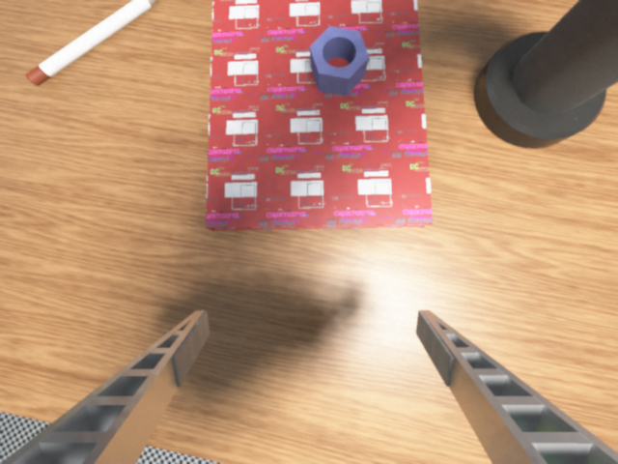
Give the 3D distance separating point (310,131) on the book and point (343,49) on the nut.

6.8 cm

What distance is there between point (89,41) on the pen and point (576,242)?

43.8 cm

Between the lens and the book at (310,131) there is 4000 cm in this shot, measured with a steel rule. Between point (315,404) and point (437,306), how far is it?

11.8 cm

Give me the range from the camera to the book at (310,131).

Roughly 21.4 cm. The 4000 cm figure must have the wrong number or unit.

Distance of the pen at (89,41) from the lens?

24 cm

